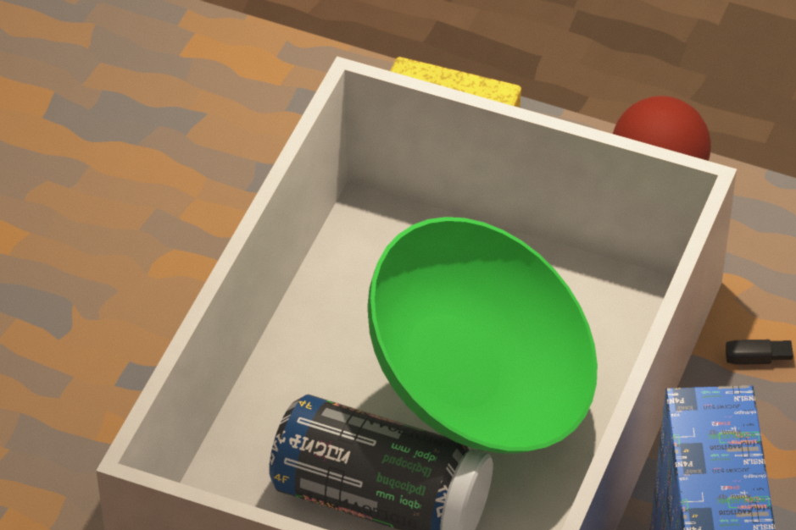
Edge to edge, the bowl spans 0.18 m.
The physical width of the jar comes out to 0.07 m.
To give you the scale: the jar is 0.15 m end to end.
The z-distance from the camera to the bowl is 2.02 m.
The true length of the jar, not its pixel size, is 0.15 m.
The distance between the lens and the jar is 1.92 m.
